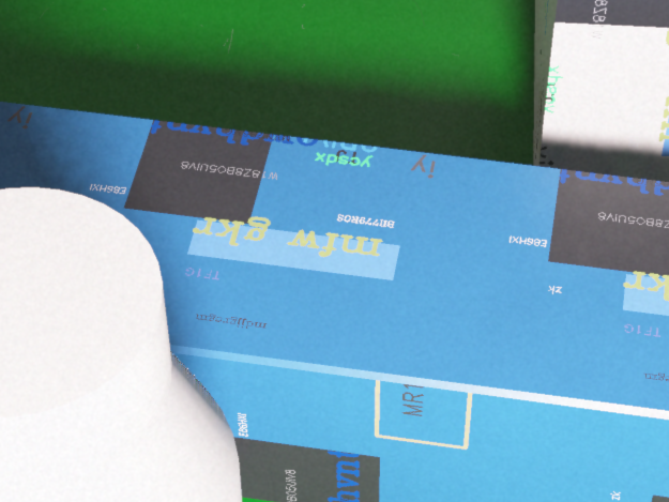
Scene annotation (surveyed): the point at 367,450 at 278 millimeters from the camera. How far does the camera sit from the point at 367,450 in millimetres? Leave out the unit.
278

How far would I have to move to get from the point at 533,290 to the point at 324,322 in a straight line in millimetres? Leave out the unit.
31

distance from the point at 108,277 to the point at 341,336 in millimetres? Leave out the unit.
86

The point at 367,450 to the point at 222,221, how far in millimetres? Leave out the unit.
41

